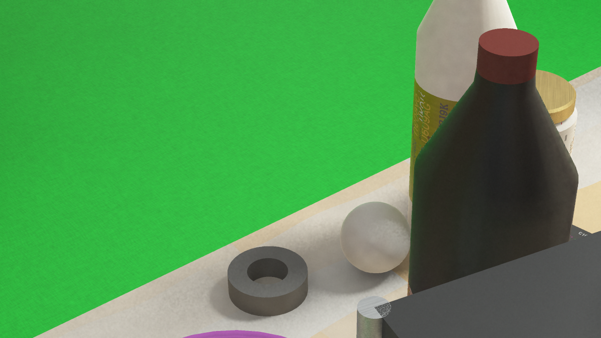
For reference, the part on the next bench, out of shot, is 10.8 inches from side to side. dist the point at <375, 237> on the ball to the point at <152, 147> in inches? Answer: 69.9
